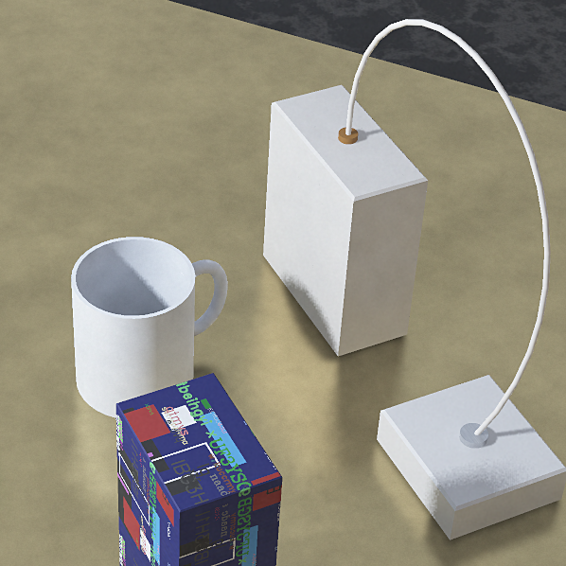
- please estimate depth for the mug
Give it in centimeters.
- 114.2 cm.
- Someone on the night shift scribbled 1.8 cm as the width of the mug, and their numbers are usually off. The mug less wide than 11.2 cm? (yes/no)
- Yes.
